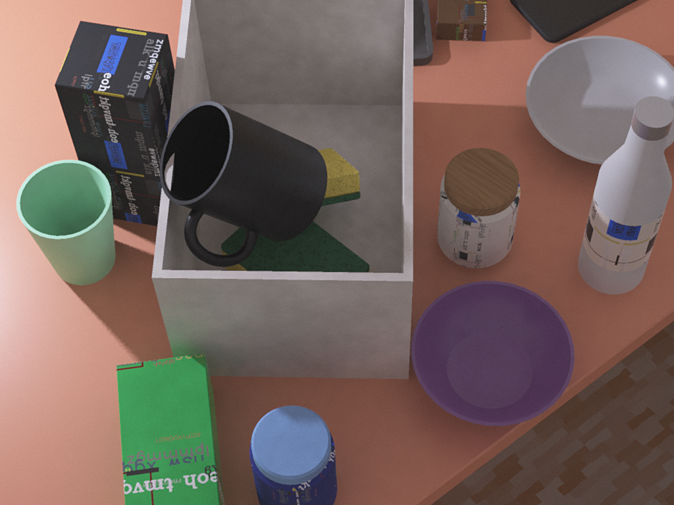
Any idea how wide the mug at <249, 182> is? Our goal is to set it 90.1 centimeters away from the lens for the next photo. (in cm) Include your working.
Depth: about 113.8 cm
Opposite edges: (161, 159), (307, 226)
Apparent span = sqrt((307 - 161)^2 + (226 - 159)^2) = 161 px
Focal length: about 1410 px
Physical span = depth * apparent span / focal length = 113.8 * 161 / 1410 = 13.0 cm
